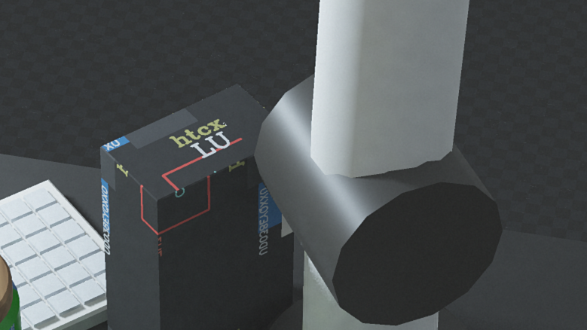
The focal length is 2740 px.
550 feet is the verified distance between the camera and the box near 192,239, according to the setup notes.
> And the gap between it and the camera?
Roughly 6 feet. The 550 feet figure must have the wrong number or unit.
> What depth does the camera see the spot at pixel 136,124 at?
~11 feet
